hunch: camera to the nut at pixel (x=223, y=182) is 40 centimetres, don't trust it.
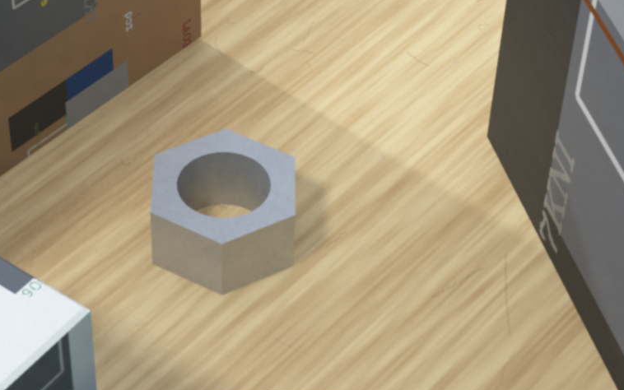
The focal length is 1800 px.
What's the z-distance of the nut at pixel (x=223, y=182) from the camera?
33.5 centimetres

